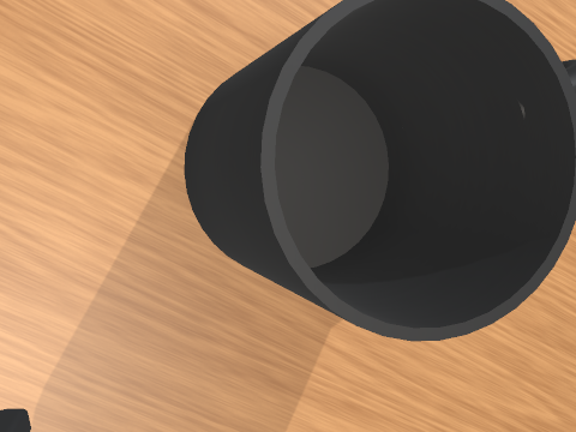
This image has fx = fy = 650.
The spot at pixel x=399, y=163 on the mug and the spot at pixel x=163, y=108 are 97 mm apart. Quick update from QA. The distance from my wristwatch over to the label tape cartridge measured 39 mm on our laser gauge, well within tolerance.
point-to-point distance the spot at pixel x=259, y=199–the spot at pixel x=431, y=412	184 mm
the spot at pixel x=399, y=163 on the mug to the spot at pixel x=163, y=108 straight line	97 mm
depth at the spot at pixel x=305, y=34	150 mm
